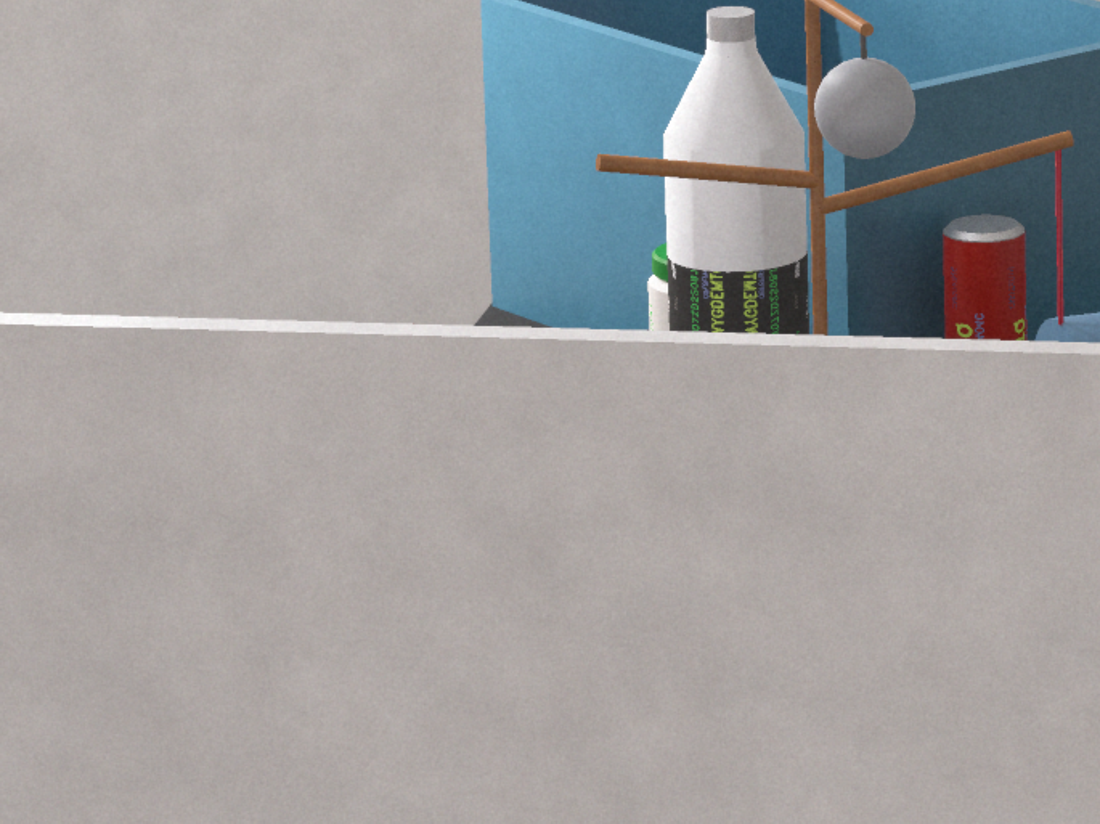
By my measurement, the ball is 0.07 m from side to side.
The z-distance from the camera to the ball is 5.07 m.
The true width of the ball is 0.07 m.
